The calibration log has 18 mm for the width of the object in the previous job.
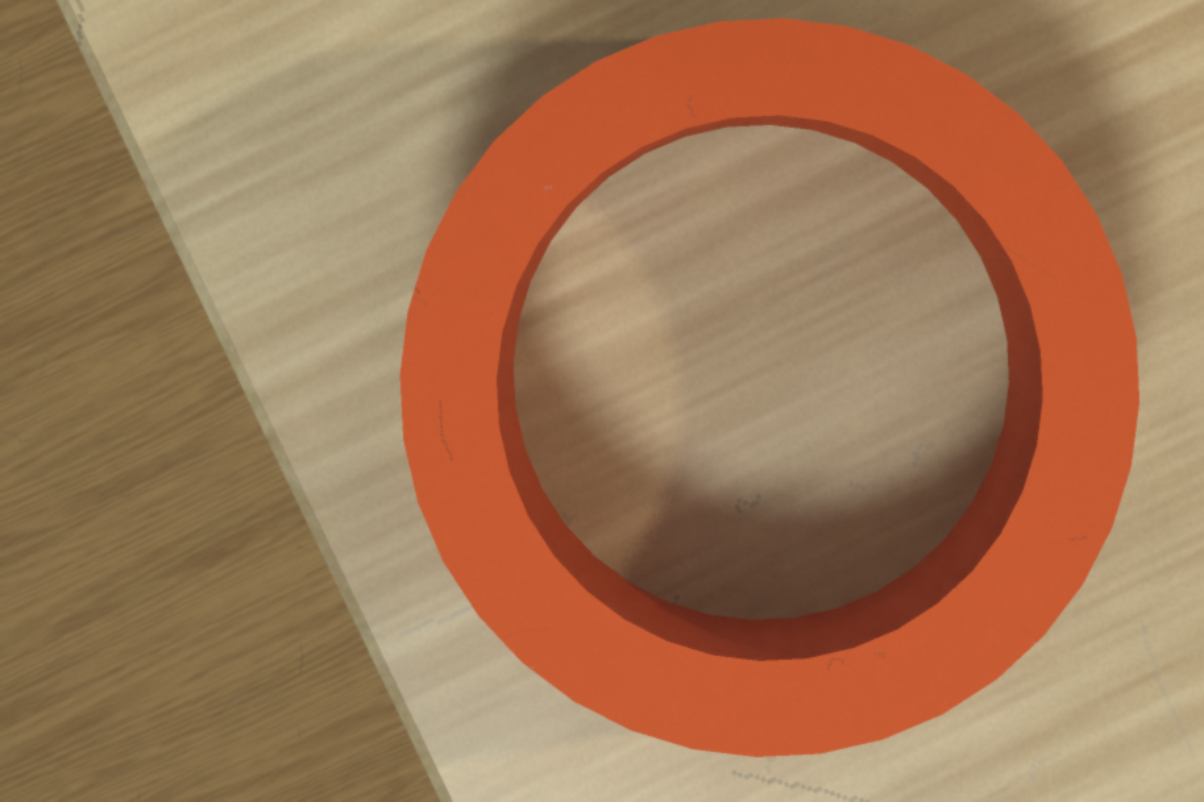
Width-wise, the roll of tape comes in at 102 mm.
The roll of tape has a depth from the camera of 468 mm.
